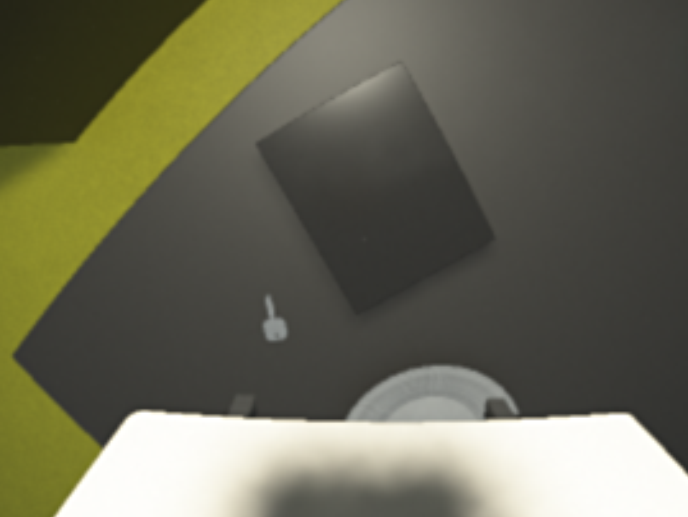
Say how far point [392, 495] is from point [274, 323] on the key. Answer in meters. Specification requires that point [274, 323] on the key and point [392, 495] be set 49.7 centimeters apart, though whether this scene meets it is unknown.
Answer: 0.432
